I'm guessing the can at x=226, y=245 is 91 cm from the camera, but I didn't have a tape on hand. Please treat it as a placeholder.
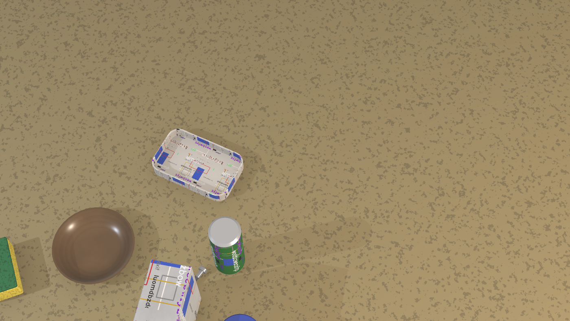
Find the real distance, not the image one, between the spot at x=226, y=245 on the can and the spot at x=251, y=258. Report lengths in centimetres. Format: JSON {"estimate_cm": 14}
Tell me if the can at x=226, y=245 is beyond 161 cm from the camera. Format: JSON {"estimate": false}
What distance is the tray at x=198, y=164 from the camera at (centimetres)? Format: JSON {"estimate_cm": 146}
